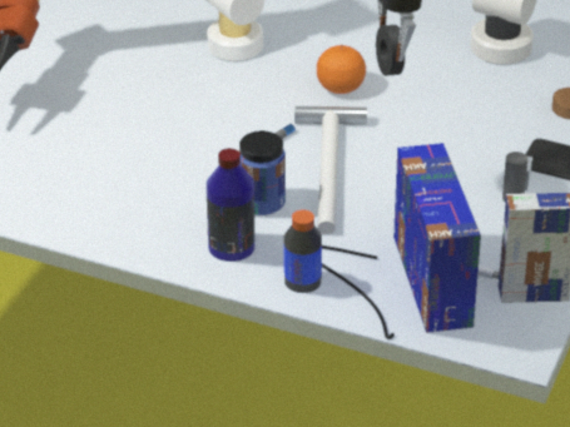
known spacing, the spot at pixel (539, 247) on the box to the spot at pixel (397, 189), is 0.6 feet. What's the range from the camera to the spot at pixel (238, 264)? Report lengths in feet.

6.6 feet

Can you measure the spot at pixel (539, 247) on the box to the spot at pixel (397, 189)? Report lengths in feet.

0.6 feet

